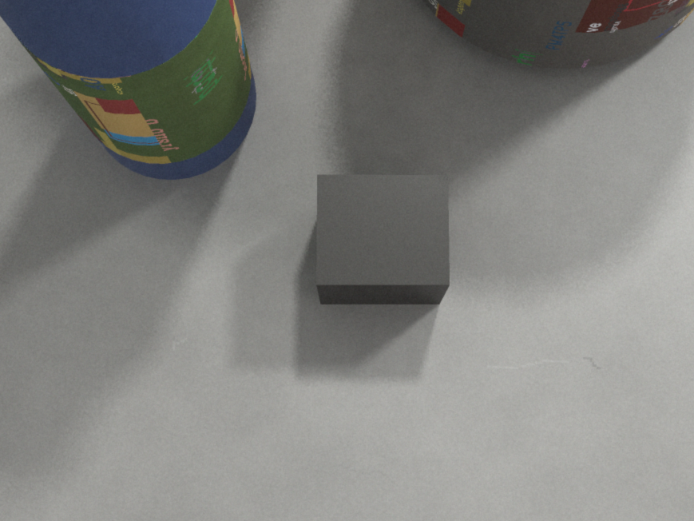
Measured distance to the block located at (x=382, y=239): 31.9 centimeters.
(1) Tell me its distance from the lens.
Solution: 31.9 centimeters
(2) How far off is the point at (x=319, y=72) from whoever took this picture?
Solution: 37 centimeters
